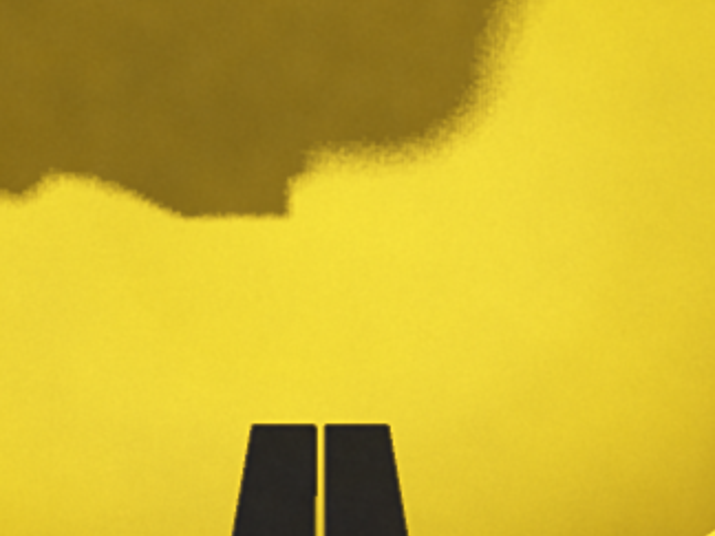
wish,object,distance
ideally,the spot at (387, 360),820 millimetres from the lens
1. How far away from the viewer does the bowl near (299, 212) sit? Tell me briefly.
Along the camera's viewing axis, the bowl near (299, 212) is 159 millimetres out.
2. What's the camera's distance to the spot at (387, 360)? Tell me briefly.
Seen from the camera, the spot at (387, 360) lies at a depth of 185 millimetres.
